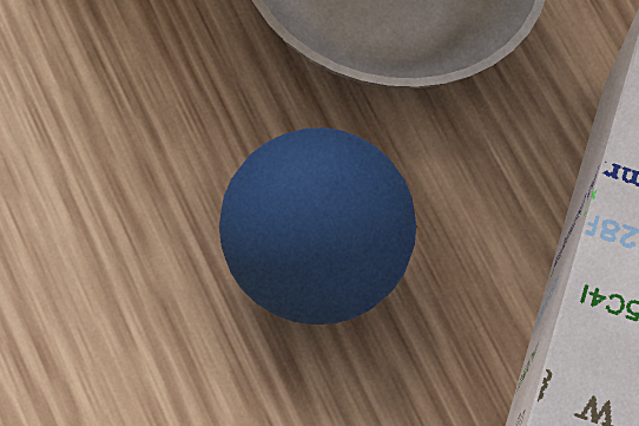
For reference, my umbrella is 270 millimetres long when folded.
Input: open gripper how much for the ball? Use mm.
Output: 55
